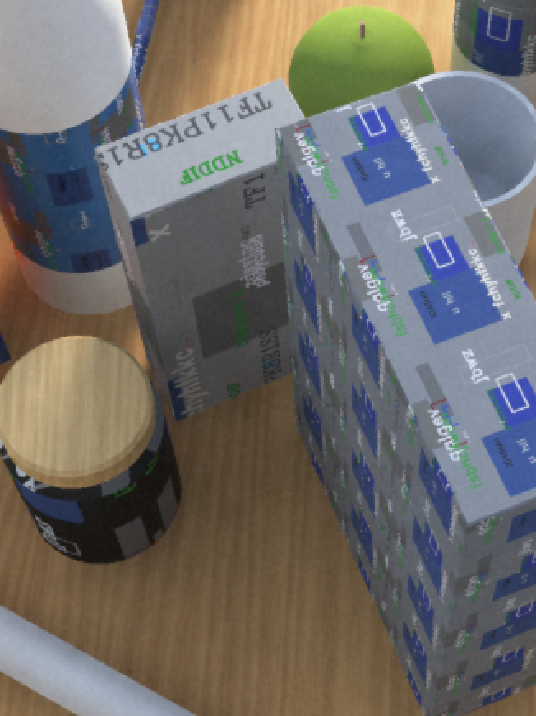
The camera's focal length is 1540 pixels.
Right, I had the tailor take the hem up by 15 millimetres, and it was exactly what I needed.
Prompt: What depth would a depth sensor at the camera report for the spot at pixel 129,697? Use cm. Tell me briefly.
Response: The distance between the lens and the spot at pixel 129,697 is 65.8 centimeters.

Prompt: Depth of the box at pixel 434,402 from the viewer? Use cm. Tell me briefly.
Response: The box at pixel 434,402 sits 48 centimeters from the camera.

